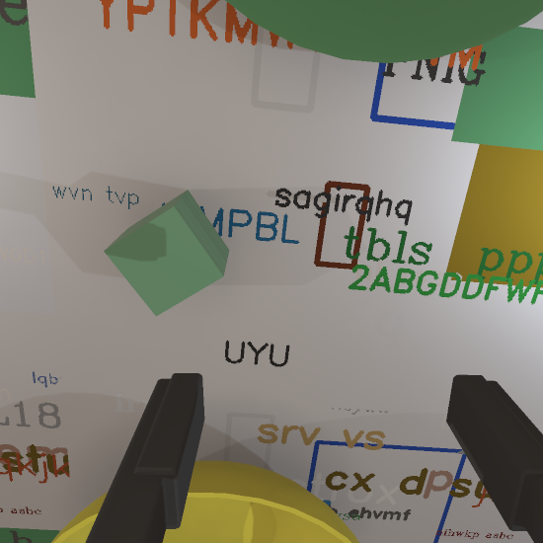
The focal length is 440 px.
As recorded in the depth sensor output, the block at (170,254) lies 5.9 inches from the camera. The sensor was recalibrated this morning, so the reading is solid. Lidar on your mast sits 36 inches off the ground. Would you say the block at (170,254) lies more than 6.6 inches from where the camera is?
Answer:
No
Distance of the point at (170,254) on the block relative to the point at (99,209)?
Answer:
1.8 inches
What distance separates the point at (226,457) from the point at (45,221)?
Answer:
5.5 inches
